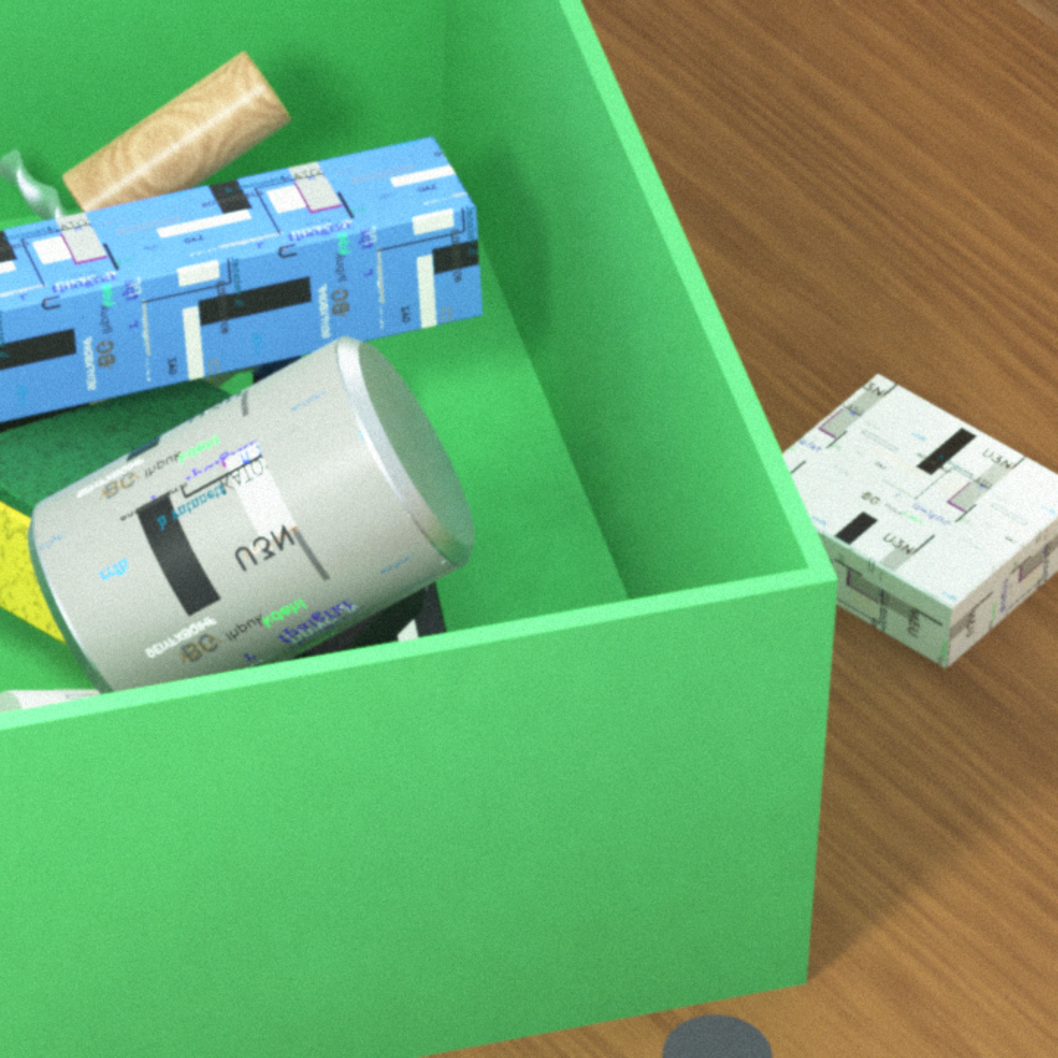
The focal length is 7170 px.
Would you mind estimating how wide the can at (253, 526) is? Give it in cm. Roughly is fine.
7
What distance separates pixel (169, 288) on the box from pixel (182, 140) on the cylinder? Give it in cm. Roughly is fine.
8
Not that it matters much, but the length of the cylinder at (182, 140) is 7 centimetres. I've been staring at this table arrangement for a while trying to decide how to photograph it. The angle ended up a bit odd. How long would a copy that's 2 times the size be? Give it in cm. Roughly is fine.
14
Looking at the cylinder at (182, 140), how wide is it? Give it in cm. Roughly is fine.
3
